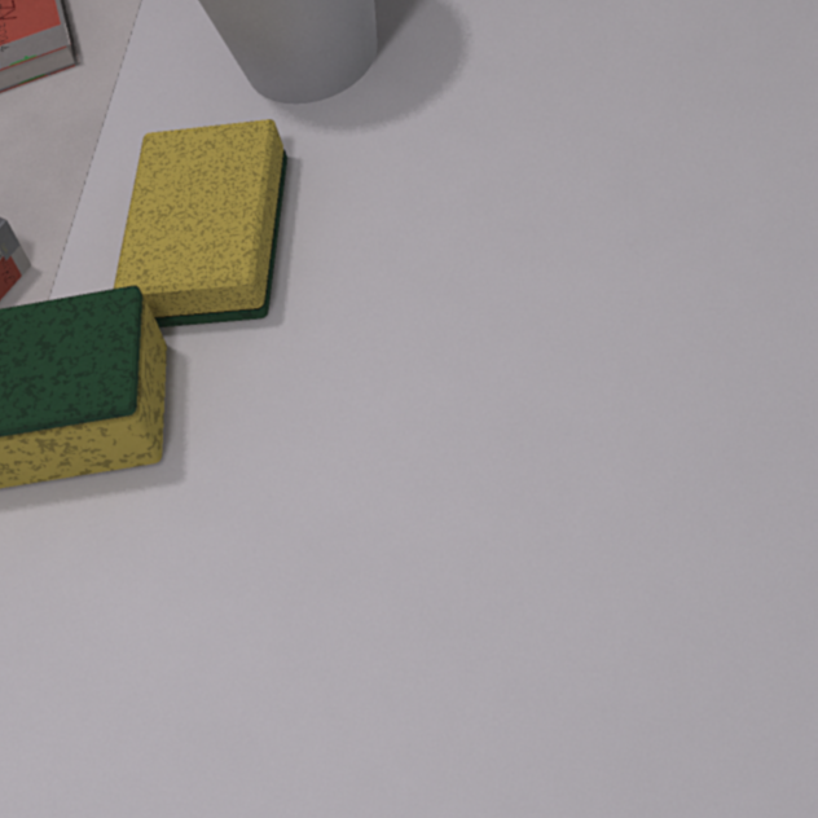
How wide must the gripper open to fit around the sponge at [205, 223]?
6.1 centimetres
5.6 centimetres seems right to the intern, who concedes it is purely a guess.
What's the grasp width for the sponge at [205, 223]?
6.1 centimetres
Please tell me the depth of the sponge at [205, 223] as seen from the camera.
71.6 centimetres
